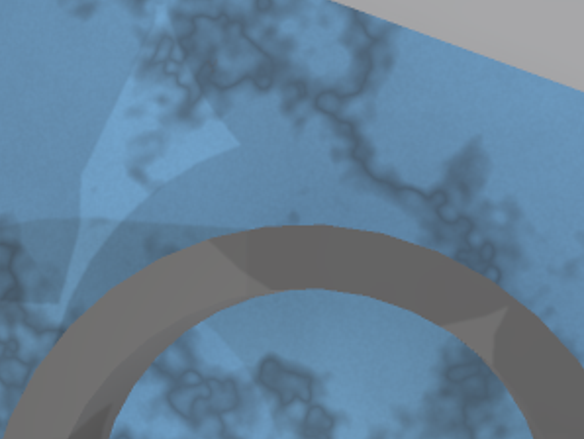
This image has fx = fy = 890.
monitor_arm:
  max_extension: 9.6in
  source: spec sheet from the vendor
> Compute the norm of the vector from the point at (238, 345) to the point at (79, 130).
1.8in
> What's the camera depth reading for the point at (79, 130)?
6.2in
